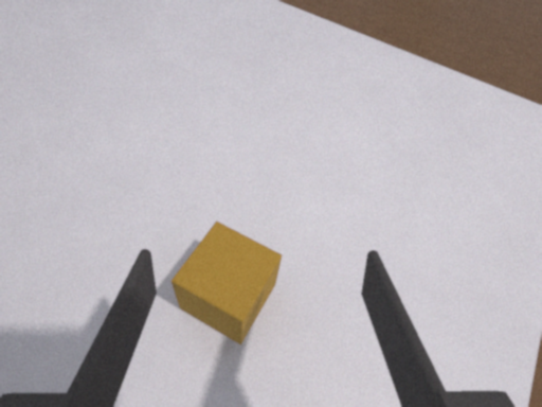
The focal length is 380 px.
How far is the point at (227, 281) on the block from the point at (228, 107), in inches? 7.4 in
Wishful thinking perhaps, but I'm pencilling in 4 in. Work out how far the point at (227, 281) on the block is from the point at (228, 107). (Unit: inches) 7.4 in
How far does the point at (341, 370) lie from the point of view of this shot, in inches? 8.6 in
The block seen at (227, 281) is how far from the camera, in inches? 7.8 in
